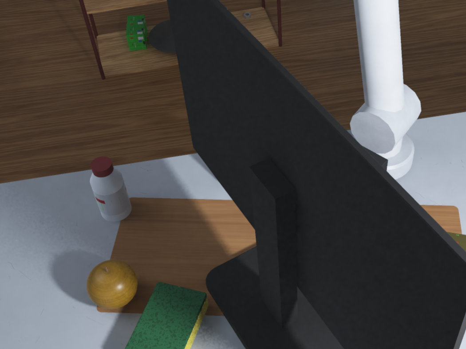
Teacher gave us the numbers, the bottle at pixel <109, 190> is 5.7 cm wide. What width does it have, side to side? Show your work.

Actual size = 5.7 cm, as given
Answer: 5.7 cm
